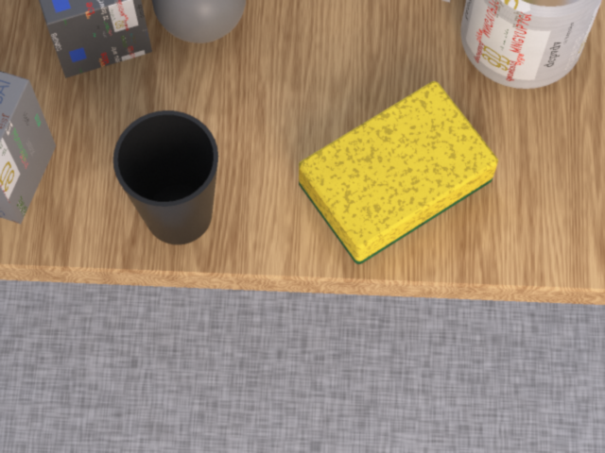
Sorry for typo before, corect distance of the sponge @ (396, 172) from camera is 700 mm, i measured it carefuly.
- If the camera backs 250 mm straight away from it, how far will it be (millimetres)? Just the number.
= 950
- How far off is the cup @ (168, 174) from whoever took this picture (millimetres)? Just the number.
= 712
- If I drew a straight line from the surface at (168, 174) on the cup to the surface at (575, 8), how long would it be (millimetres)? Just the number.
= 223
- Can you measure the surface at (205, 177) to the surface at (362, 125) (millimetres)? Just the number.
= 86
